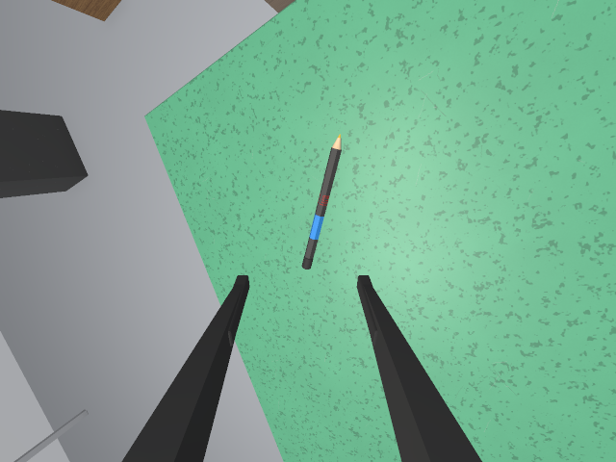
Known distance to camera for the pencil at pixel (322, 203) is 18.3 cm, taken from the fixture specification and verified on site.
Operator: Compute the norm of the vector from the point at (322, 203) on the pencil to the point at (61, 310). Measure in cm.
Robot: Around 235.1 centimeters.
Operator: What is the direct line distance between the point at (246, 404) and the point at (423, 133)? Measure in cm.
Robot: Around 137.3 centimeters.
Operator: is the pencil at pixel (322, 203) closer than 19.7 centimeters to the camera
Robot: Yes.
